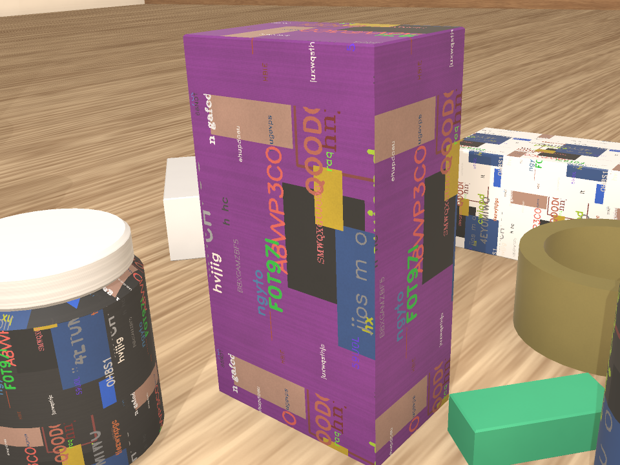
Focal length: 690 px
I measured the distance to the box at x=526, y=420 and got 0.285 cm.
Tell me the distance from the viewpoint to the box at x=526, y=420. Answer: That 0.285 cm doesn't fit this picture. I'd estimate 0.285 m.
